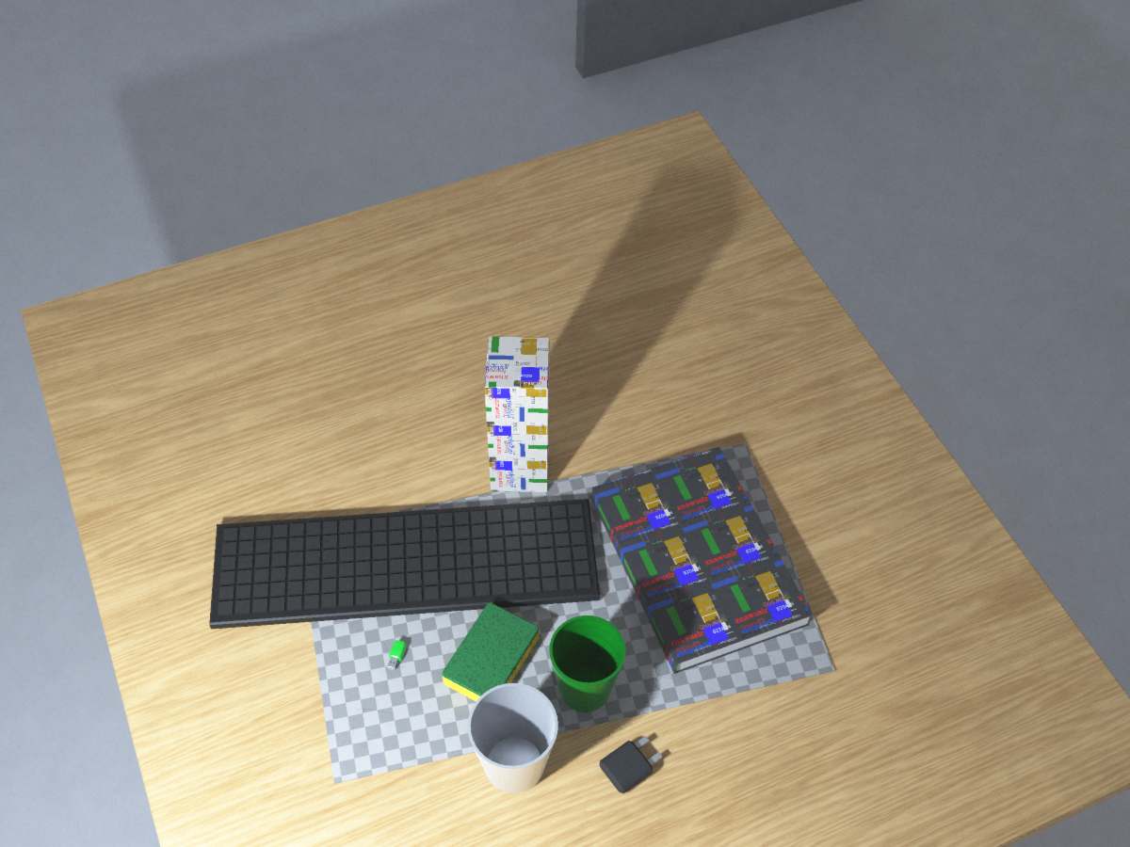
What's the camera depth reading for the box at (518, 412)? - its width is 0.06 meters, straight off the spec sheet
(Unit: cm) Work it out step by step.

True size = 6.0 cm (as stated)
Edges: (485, 413), (548, 414)
Size in the image = √((548 − 485)² + (414 − 413)²) = 63 px
Focal length ≈ 1300 px
Distance = focal length × true size ÷ size in the image = 1300 × 6.0 ÷ 63 = 123.8 cm
